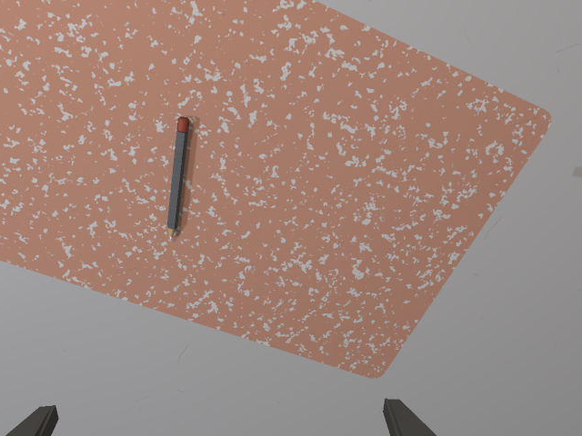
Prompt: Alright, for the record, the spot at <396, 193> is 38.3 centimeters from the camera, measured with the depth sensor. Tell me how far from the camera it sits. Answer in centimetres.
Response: 38.3 centimeters from the camera.

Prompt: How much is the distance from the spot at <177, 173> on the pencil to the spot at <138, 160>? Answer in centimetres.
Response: Straight line: 3.1 centimeters.

